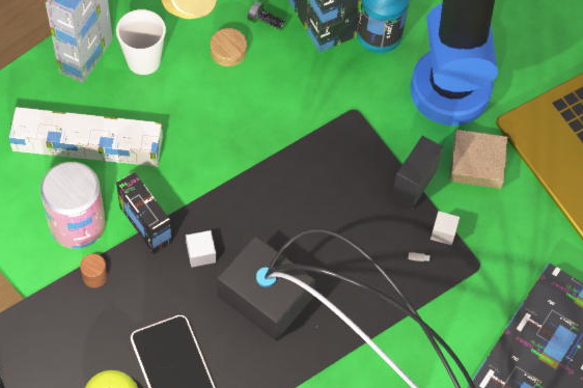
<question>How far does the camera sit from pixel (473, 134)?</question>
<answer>6.5 feet.</answer>
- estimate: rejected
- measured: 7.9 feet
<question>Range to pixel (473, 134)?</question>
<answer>7.9 feet.</answer>
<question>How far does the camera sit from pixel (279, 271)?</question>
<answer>7.3 feet.</answer>
